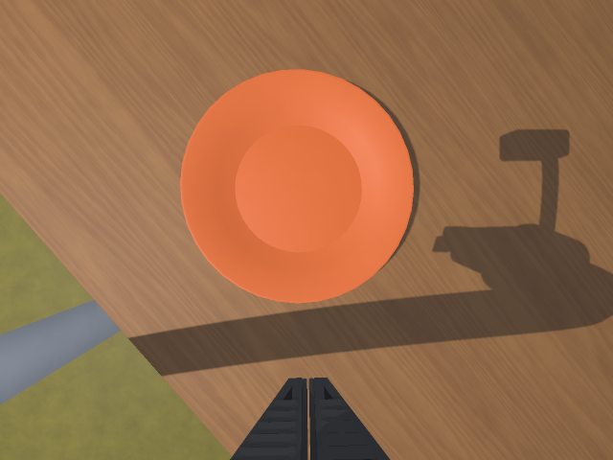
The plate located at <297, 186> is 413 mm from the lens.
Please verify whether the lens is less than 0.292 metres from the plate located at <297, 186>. No.
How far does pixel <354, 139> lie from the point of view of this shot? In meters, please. ~0.414 metres.
